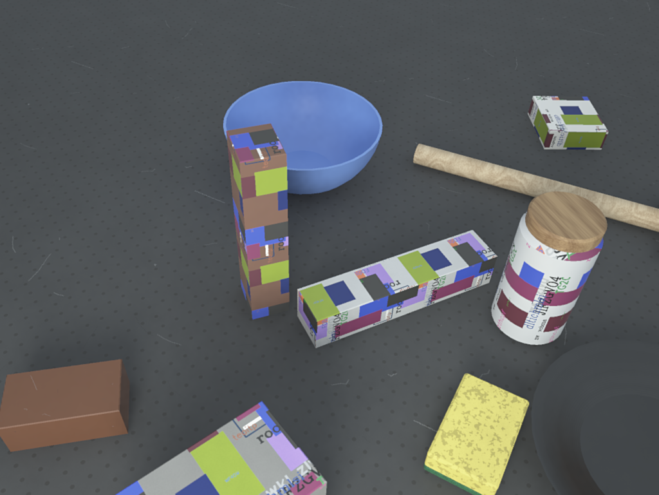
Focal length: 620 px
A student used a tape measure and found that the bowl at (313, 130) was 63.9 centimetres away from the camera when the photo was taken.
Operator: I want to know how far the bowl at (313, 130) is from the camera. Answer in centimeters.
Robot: From what you told me, 63.9 centimetres.
